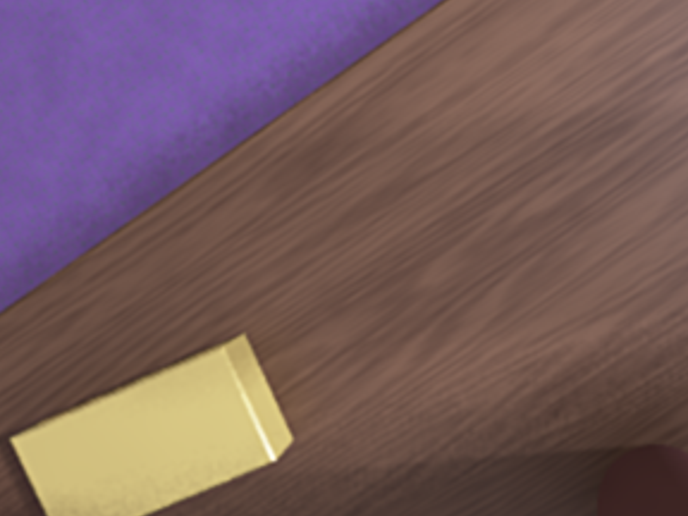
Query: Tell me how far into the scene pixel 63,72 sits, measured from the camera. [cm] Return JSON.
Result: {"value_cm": 140.1}
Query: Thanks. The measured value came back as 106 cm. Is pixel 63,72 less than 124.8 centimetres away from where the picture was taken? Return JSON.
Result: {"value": true}
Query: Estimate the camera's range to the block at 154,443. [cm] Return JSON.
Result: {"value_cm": 27.9}
